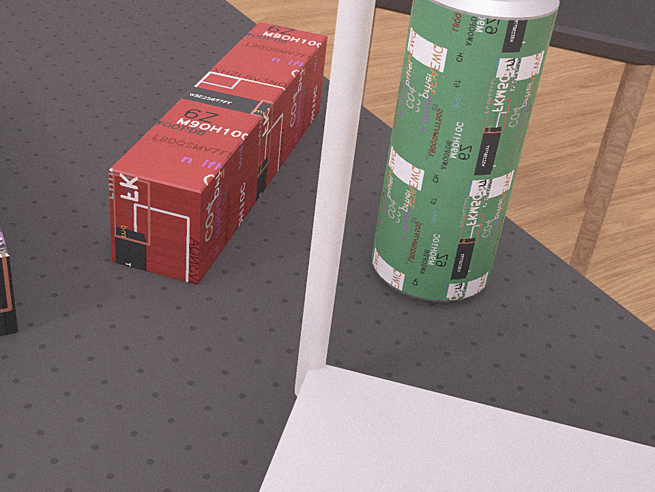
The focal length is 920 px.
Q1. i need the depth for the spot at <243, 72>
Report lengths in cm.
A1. approximately 45.9 centimeters

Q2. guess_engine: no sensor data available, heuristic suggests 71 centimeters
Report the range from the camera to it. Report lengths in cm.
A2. approximately 45.9 centimeters

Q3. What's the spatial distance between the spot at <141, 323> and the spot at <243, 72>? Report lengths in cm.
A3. approximately 15.3 centimeters

